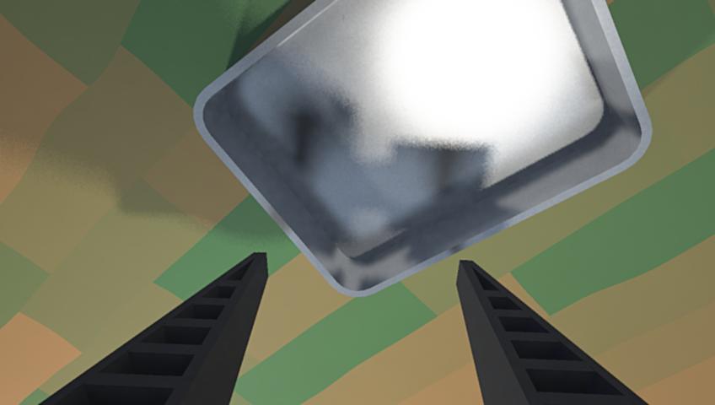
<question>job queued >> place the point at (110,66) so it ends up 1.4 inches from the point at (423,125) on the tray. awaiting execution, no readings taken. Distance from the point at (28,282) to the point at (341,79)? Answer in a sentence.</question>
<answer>Between the point at (341,79) and the point at (28,282), the distance is 6.7 inches.</answer>
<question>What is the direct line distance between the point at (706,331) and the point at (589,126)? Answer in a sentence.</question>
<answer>From the point at (706,331) to the point at (589,126) it is 4.6 inches.</answer>
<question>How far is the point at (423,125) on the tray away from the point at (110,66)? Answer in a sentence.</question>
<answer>Taking depth into account, the point at (423,125) on the tray and the point at (110,66) are 4.2 inches apart.</answer>
